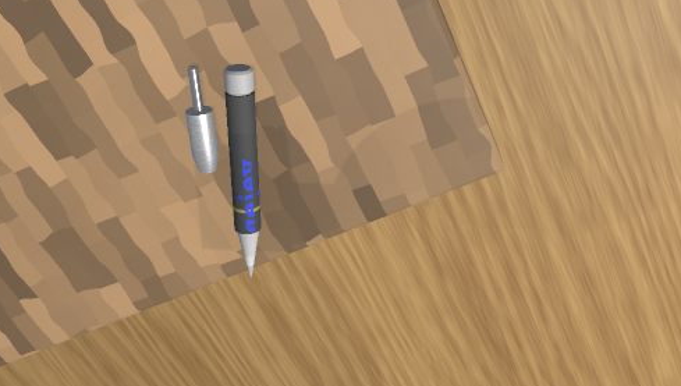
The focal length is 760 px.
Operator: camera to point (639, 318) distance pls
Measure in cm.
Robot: About 109.5 cm.
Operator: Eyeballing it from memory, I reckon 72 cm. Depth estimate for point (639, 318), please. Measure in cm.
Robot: About 109.5 cm.
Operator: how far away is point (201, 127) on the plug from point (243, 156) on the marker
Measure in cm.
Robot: About 2 cm.
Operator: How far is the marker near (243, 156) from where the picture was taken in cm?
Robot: About 30.3 cm.
